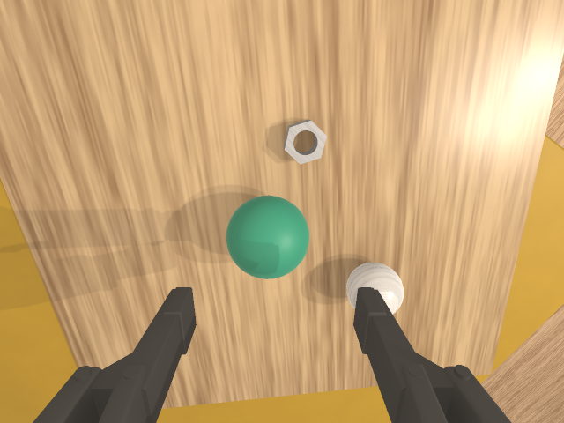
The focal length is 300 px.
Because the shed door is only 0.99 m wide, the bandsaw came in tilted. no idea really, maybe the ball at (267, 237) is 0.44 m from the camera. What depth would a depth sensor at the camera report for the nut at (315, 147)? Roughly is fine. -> roughly 0.21 m
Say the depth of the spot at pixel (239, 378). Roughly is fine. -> roughly 0.29 m
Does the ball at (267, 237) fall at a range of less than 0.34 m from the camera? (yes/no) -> yes
